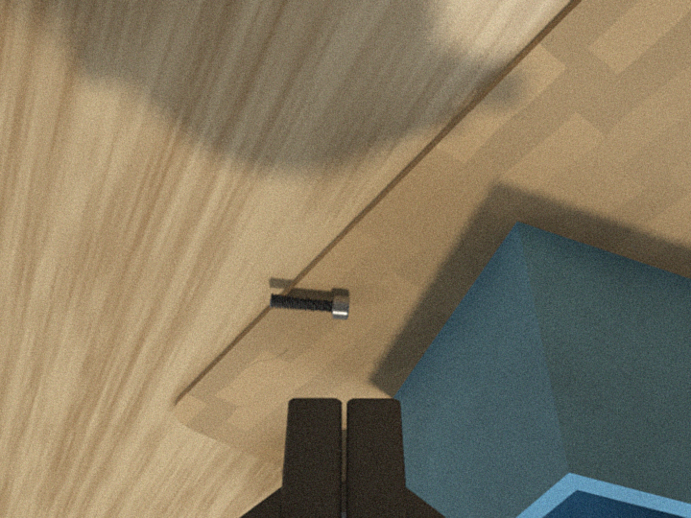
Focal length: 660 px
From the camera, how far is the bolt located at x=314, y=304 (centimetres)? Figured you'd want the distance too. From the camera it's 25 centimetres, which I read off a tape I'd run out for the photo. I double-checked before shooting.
25cm
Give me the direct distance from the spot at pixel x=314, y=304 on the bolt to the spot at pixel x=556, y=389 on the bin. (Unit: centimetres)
10.3cm
